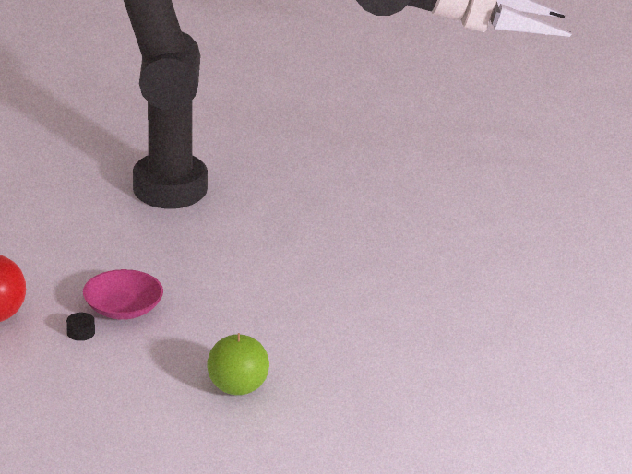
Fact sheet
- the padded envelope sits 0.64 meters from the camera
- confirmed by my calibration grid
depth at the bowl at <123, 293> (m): 2.68
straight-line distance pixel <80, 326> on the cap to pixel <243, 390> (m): 0.23
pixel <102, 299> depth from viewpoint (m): 2.67
